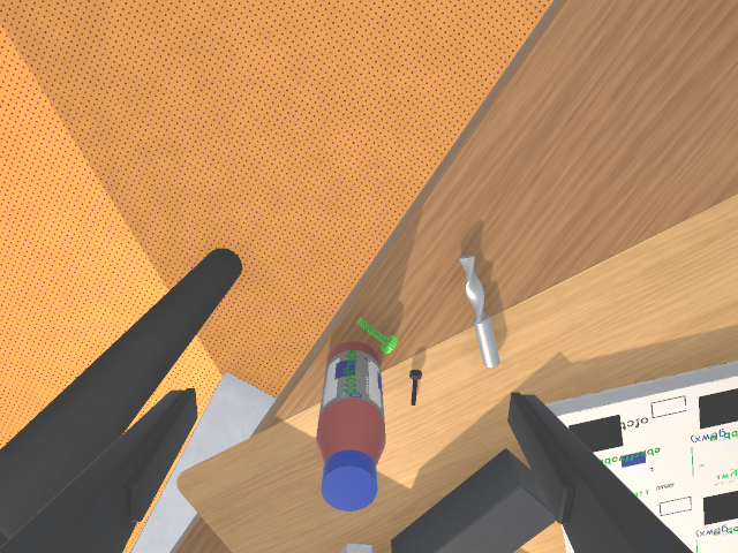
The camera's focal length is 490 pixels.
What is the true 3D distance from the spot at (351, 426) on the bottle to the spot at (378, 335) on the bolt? About 9.7 centimeters apart.
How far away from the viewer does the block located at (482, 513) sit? The block located at (482, 513) sits about 38 centimeters away.
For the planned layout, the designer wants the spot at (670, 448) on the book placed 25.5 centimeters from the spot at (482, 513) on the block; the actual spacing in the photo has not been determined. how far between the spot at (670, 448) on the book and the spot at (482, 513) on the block approx 16.1 centimeters
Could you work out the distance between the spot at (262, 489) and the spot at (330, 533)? They're about 7.7 centimeters apart.
